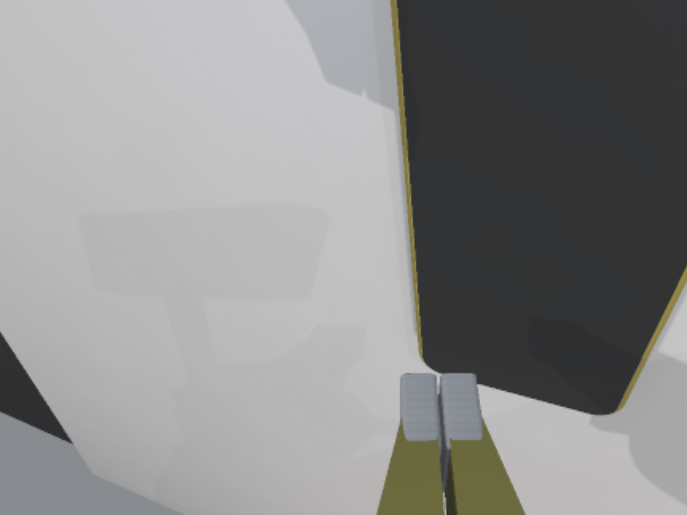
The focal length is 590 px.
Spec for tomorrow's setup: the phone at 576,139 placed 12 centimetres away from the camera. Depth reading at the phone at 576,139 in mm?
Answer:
117
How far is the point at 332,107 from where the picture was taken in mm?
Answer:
150
